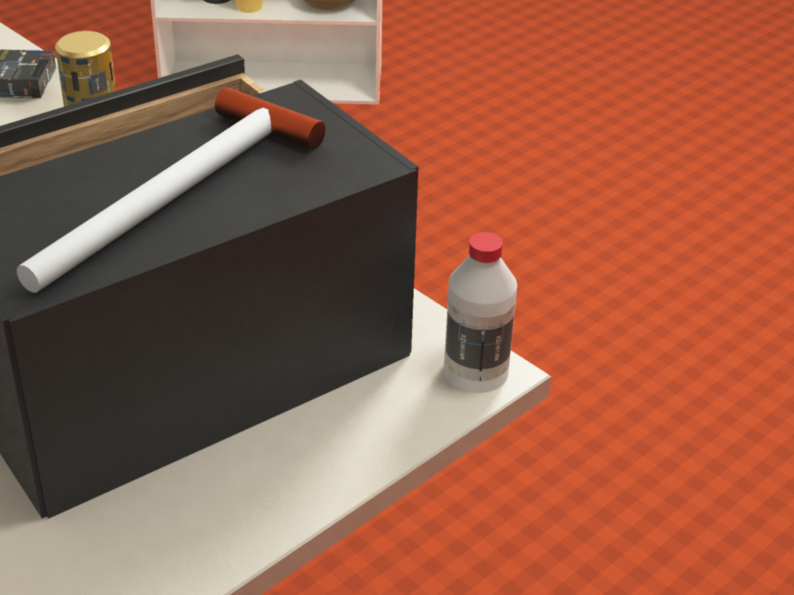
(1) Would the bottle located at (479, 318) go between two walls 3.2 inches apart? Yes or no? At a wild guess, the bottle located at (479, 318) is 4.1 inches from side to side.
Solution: Yes
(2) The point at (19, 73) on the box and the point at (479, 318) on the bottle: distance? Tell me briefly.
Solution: Straight line: 31.9 inches.
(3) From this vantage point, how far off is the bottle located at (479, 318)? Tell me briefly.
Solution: It's 46.8 inches away.
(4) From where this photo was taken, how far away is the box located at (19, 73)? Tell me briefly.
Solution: I'd say 67.3 inches.
